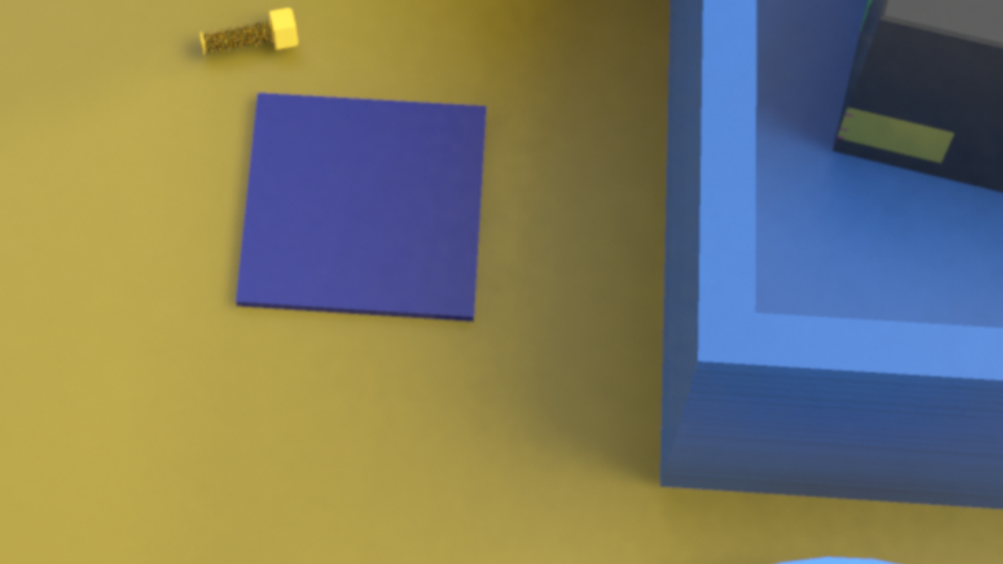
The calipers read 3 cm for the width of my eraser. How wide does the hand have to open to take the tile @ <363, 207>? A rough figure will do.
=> Approximately 6 cm.
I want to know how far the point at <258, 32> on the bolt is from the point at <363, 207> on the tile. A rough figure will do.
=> Approximately 5 cm.
